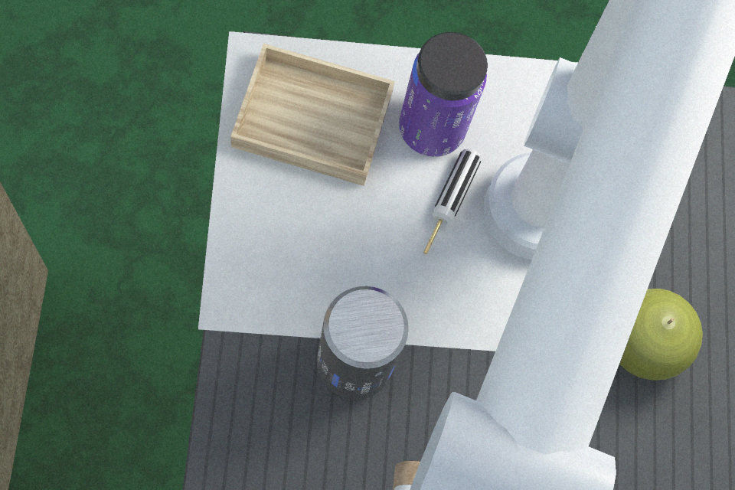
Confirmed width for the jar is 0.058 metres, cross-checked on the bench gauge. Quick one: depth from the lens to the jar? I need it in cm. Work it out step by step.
True size: about 5.8 cm (given)
Edge pixels: (408, 82), (476, 105)
Size in the image = sqrt((476 - 408)^2 + (105 - 82)^2) = 72 px
Focal length: about 1180 px
Distance = focal length * true size / size in the image = 1180 * 5.8 / 72 = 95.1 cm
